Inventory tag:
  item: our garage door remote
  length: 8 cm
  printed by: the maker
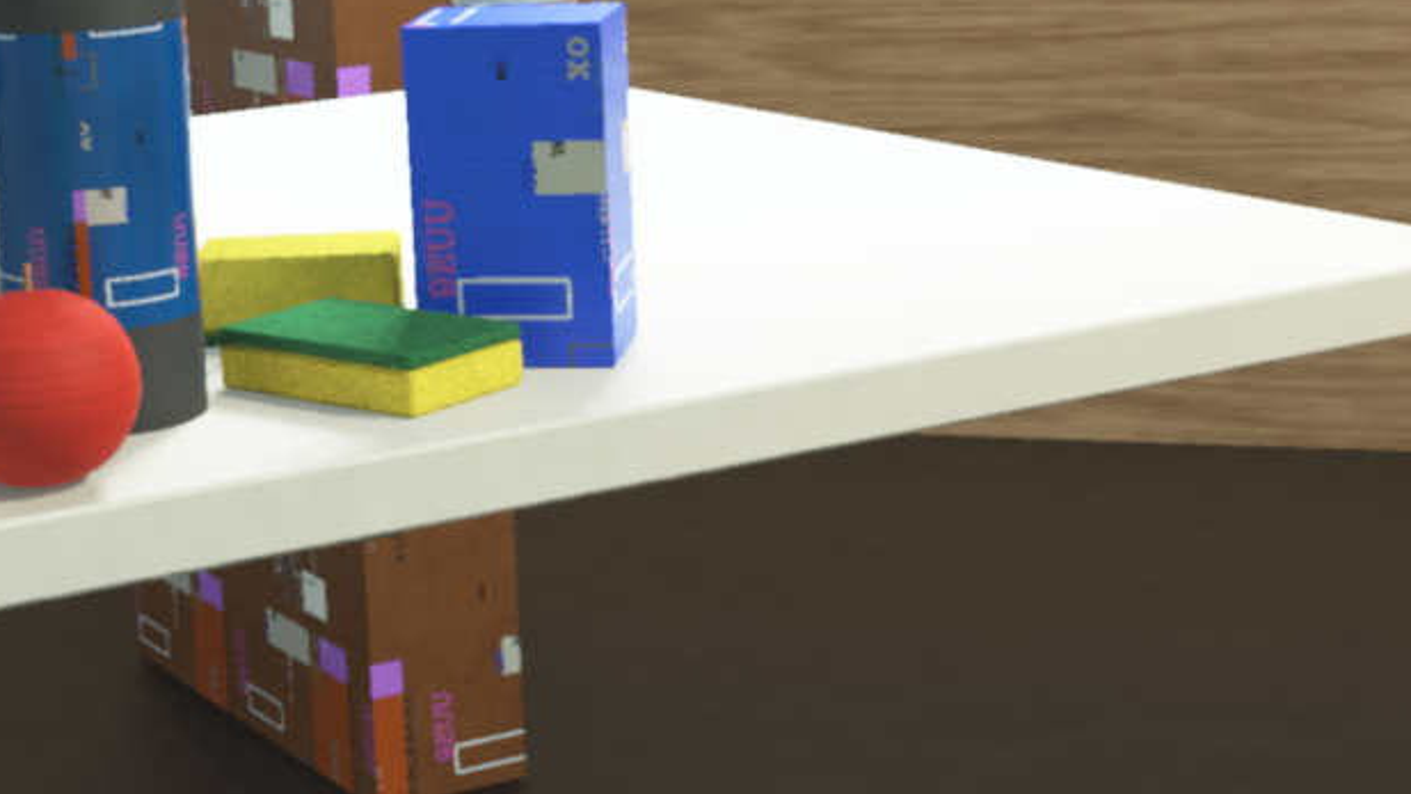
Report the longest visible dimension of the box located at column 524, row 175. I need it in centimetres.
14cm
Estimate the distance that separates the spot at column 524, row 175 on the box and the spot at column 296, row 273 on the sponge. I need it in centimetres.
12.2cm
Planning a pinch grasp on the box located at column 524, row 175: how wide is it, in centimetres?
8.7cm
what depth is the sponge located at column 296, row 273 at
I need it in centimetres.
125.2cm
